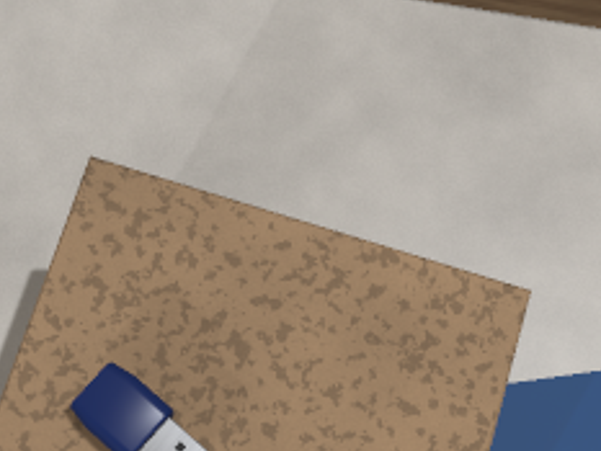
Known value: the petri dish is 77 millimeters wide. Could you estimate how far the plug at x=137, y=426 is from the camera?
About 245 millimeters.

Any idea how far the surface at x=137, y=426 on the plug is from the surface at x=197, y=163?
About 150 millimeters.

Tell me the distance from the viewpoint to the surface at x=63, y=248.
About 266 millimeters.

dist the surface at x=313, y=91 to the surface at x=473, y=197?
About 65 millimeters.

